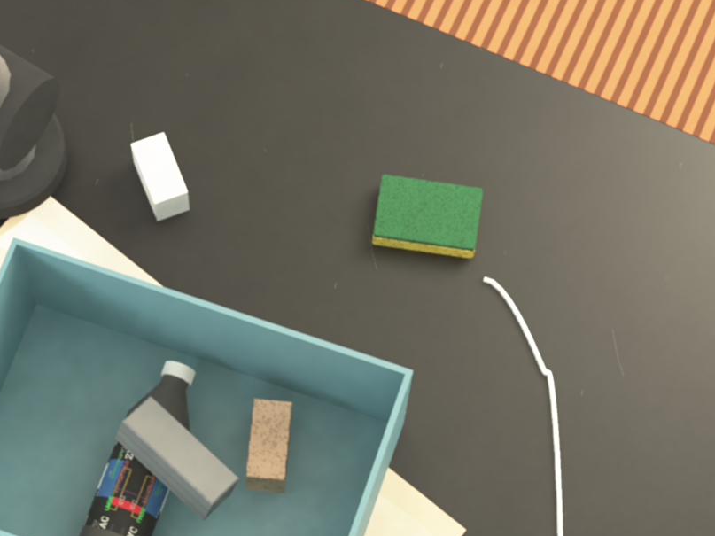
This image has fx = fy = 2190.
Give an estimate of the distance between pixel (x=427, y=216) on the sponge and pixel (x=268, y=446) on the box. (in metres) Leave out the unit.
0.29
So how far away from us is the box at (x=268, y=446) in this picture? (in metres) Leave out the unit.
2.03
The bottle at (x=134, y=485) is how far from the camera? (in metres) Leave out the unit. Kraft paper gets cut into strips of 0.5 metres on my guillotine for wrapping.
2
